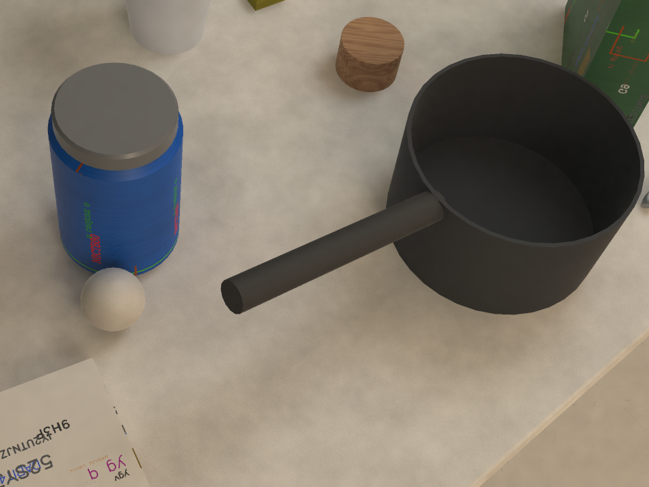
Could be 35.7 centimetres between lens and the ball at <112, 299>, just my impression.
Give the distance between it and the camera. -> Looks like 72.9 centimetres.
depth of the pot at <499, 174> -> Approximately 87.6 centimetres.
